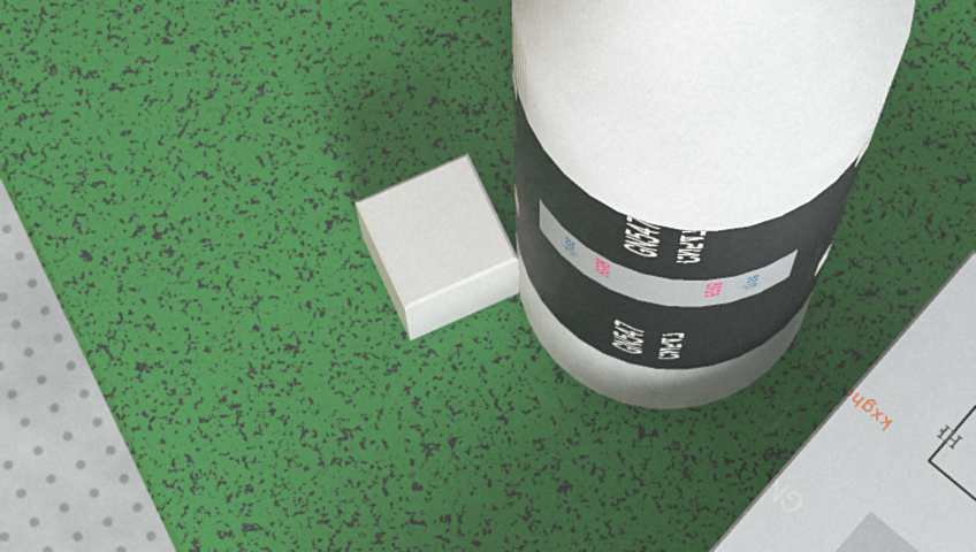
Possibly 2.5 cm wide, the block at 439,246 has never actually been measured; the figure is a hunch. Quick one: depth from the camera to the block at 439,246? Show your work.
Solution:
Real size ~ 3.4 cm
Opposite edges: (378, 273), (498, 220)
Apparent size = sqrt((498 - 378)**2 + (273 - 220)**2) = 131 px
Focal length ~ 2590 px
Distance from the camera = focal length * real size / apparent size = 2590 * 3.4 / 131 = 67.2 cm
